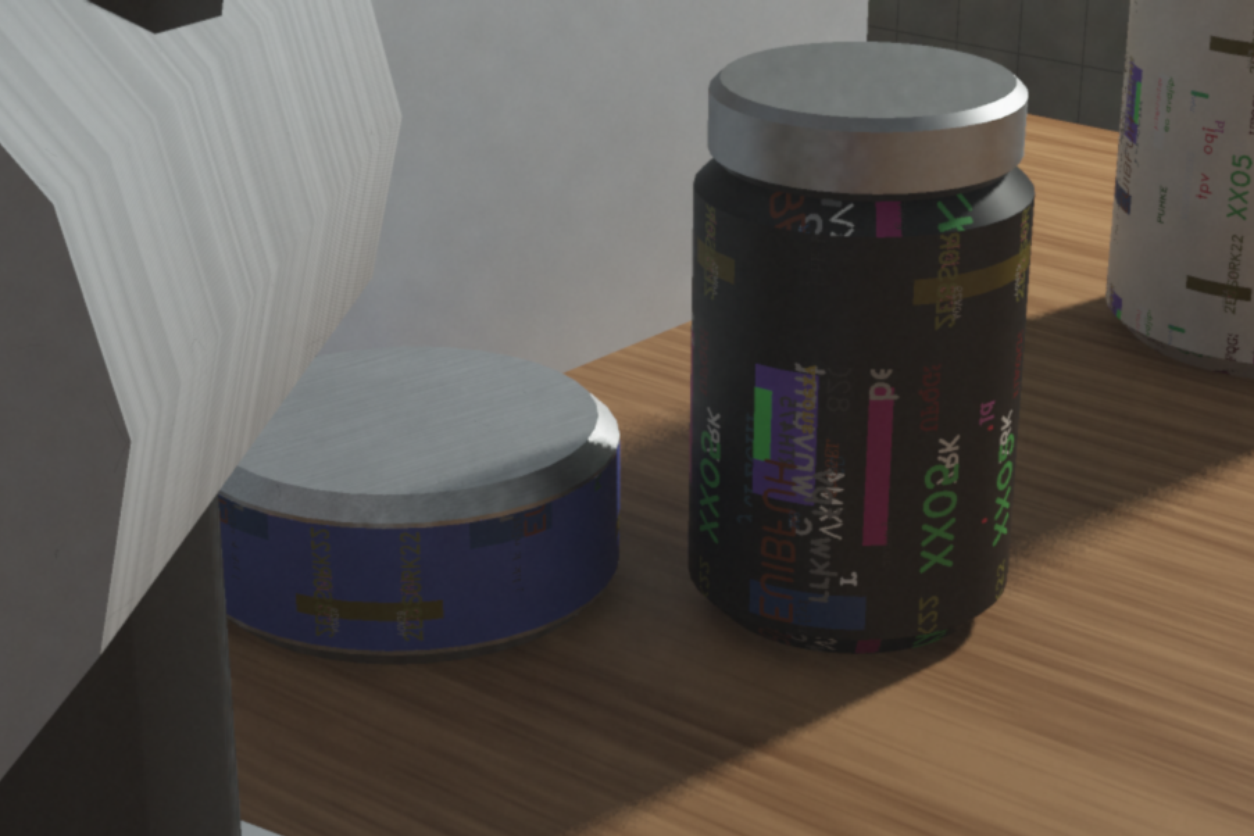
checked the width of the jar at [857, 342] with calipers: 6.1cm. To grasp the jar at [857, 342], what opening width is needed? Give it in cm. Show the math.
True span ~ 6.1 cm, as given
There's nothing to calculate: the width is 6.1 cm.
